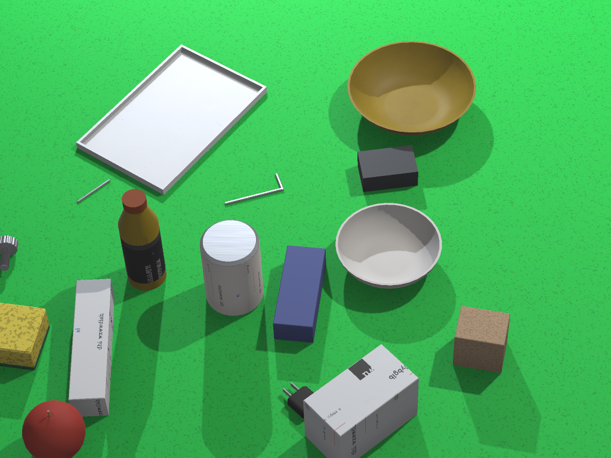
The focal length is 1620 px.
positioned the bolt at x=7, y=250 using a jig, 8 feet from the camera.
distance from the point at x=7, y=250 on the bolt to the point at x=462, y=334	2 feet
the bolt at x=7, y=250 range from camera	8 feet
